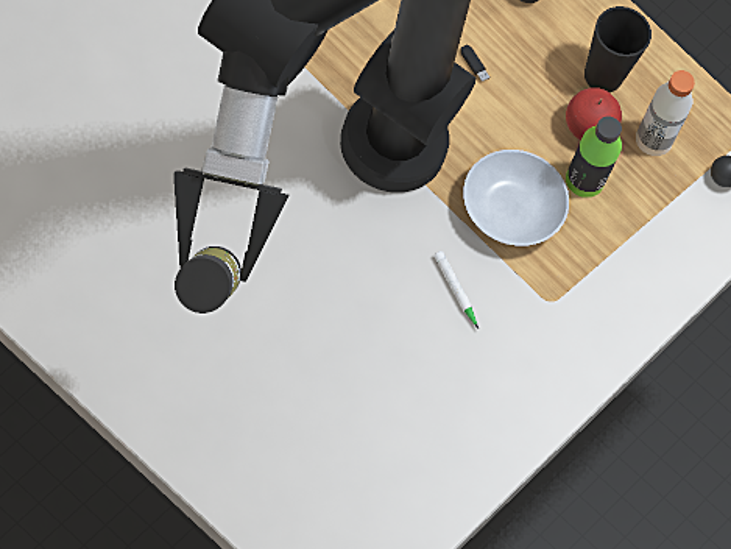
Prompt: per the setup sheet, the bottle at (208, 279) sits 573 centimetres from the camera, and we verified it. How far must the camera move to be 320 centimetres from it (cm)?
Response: 253 centimetres

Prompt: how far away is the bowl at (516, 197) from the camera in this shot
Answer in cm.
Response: 652 centimetres

